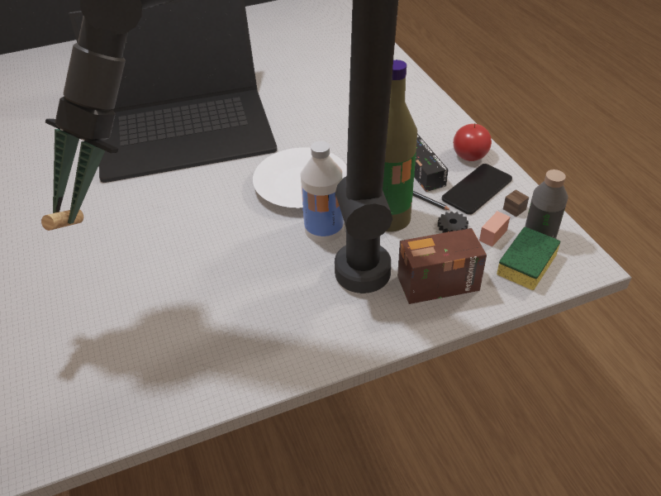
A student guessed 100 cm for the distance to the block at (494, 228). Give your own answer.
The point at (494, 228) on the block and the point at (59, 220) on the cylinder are 67.4 cm apart.
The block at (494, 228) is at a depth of 110.3 cm.
